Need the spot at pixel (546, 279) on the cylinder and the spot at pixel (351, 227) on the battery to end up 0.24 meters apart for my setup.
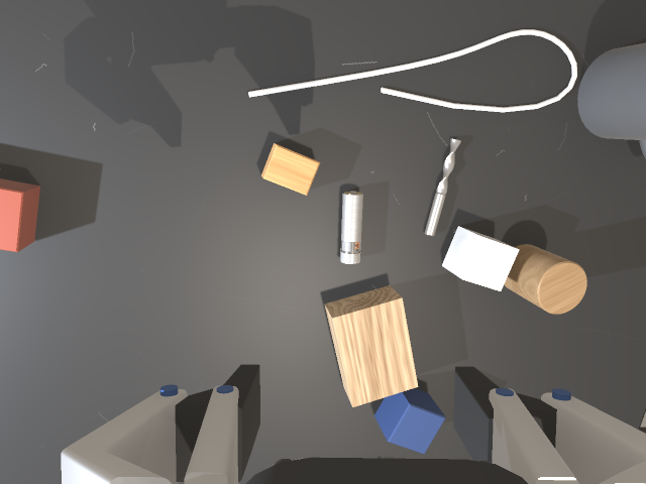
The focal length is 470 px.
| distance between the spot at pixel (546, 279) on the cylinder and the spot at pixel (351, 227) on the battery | 0.14 meters |
